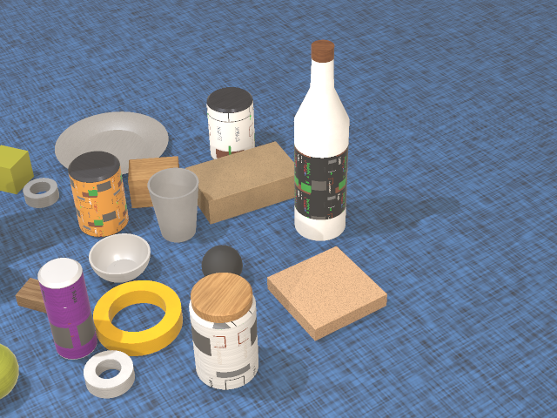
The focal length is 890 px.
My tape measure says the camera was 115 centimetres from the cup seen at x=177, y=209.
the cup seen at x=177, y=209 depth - 115 centimetres
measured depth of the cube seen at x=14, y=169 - 126 centimetres
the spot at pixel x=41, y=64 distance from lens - 157 centimetres
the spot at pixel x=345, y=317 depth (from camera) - 106 centimetres
